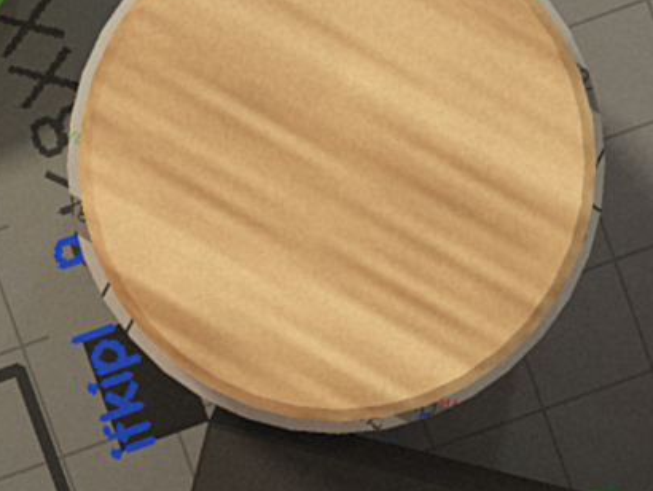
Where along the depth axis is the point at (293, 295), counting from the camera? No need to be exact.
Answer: About 38 centimetres.
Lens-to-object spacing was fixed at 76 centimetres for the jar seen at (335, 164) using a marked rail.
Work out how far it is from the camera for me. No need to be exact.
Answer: That's given as 76 centimetres.
